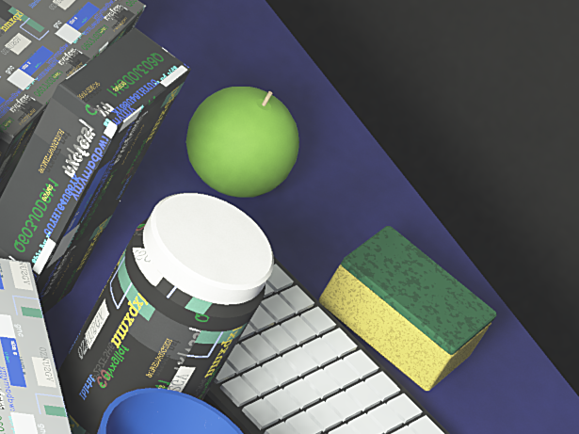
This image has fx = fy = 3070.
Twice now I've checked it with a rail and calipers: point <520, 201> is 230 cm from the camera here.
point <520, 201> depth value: 230 cm.
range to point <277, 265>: 188 cm.
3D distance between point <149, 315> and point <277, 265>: 26 cm.
